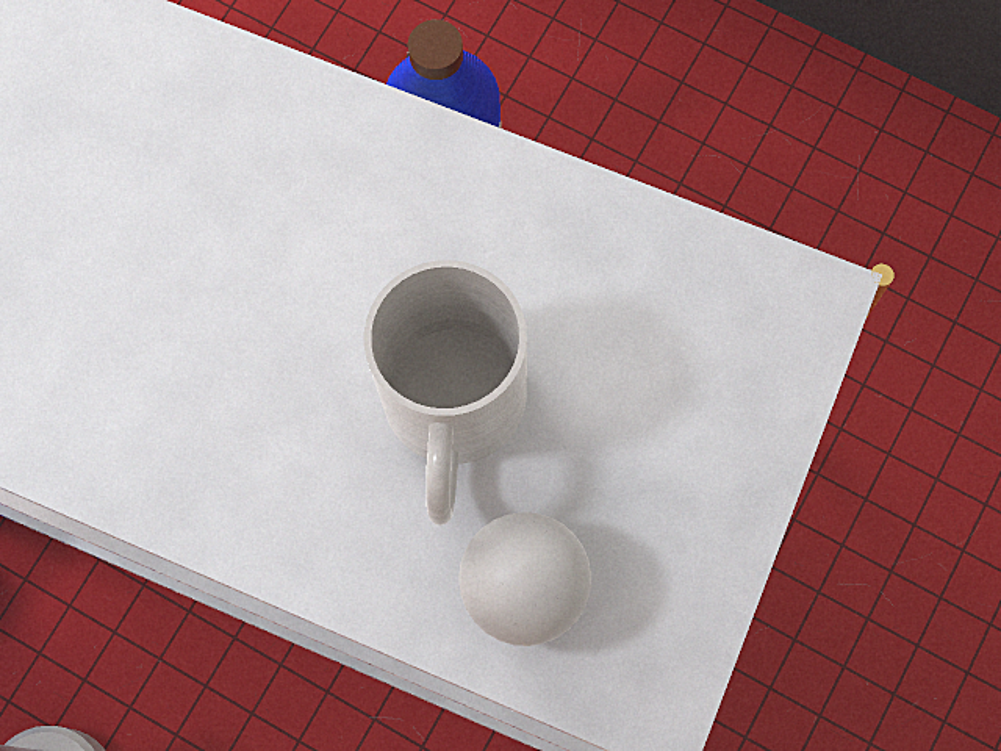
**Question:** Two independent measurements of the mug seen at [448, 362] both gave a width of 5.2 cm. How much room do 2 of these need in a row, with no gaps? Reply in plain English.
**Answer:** Going by the figure you gave, it's 10.4 cm.

